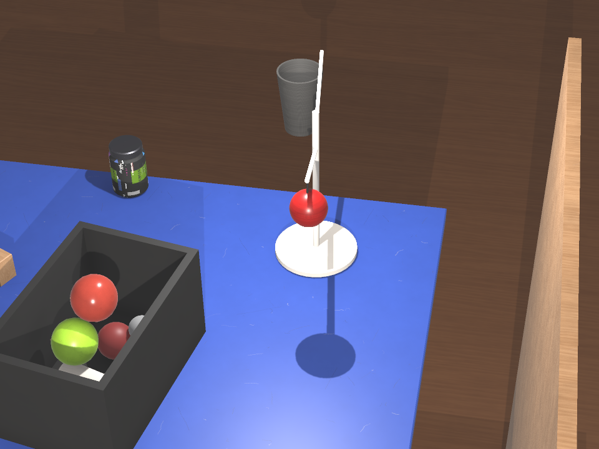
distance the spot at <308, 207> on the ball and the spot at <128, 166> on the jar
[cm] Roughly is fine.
50 centimetres
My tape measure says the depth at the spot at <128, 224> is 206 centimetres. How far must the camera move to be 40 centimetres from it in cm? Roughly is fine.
166 centimetres
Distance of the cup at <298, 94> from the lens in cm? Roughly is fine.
191 centimetres
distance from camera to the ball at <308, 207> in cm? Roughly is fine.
169 centimetres
